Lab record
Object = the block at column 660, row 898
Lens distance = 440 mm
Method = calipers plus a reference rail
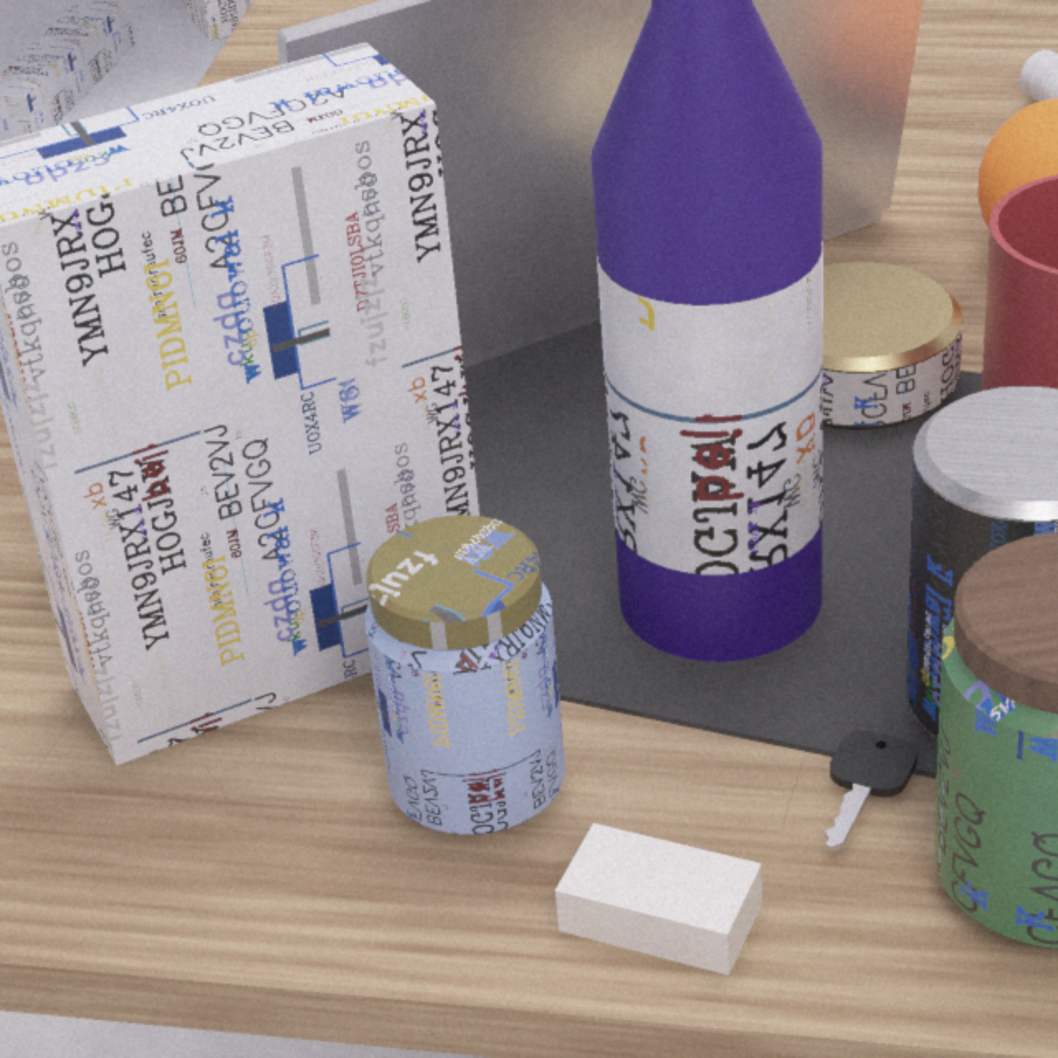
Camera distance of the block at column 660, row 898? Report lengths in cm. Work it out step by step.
Distance = 44.0 cm (as stated)
Answer: 44.0 cm
